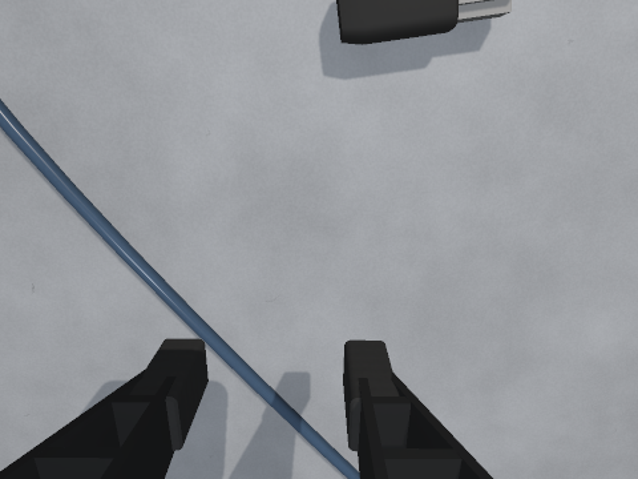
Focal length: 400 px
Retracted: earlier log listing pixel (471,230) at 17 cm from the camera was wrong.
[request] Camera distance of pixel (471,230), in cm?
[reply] 13.5 cm
